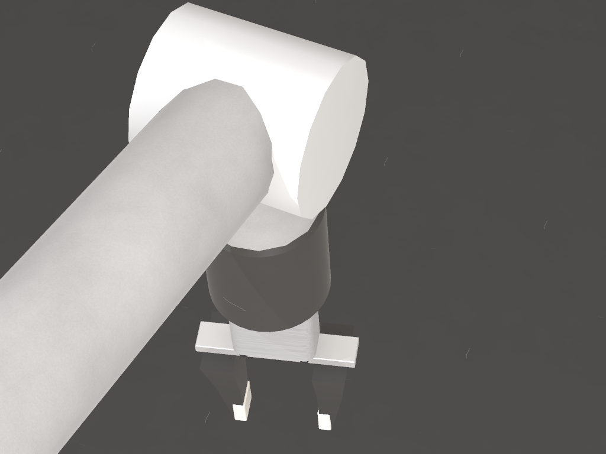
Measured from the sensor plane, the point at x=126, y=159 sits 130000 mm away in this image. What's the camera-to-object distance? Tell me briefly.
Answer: Roughly 782 mm. The 130000 mm figure must have the wrong number or unit.
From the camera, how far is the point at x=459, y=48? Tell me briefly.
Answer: Maybe 2849 mm.
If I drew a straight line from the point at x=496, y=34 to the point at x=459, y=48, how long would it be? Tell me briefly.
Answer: My estimate is 66 mm.
